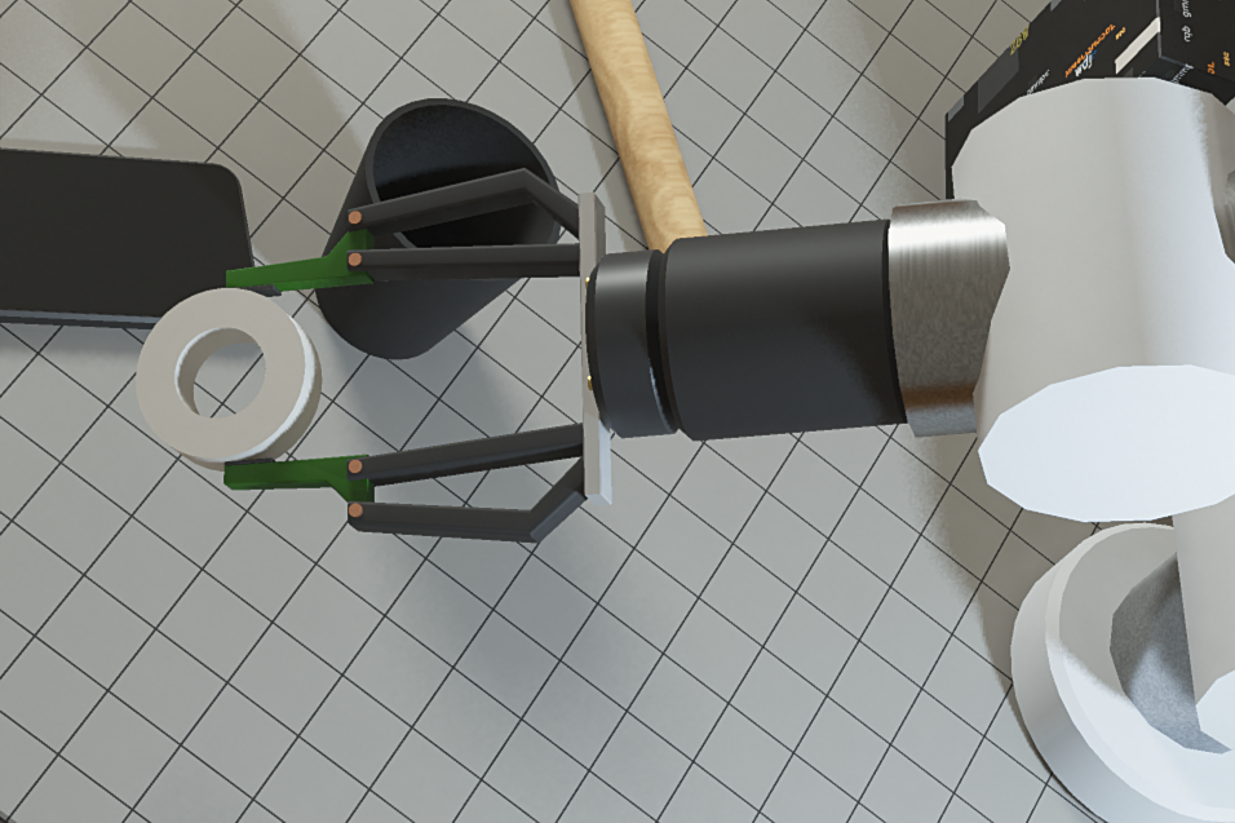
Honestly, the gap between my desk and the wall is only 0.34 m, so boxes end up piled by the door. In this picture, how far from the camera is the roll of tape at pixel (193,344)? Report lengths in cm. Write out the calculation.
Actual size ≈ 6.3 cm
Endpoints: (161, 318), (295, 442)
Apparent size = √((295 - 161)² + (442 - 318)²) = 183 px
Focal length ≈ 3610 px
Distance = focal length · actual size / apparent size = 3610 · 6.3 / 183 = 124.3 cm
